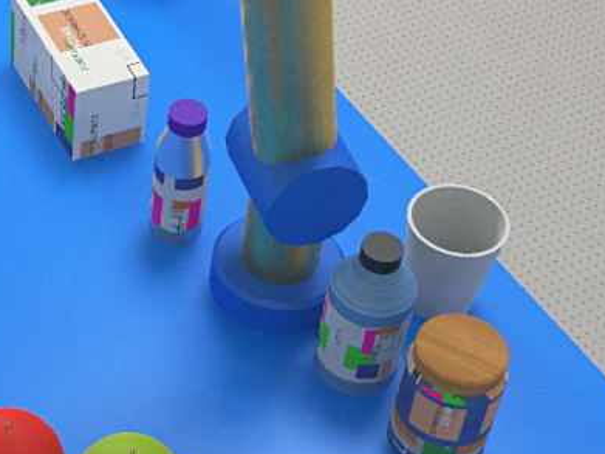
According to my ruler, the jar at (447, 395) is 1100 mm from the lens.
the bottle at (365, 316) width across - 58 mm
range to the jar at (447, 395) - 1100 mm
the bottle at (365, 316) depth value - 1150 mm
